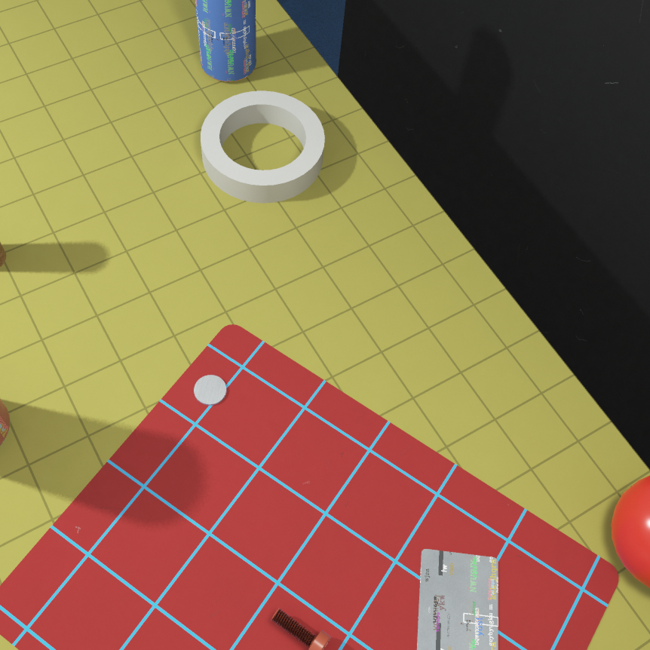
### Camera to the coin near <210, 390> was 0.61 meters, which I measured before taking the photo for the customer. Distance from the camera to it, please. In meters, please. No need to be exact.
0.61 meters, going by the figure you gave.

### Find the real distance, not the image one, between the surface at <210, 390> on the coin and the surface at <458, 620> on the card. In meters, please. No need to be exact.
It comes to 0.24 meters.

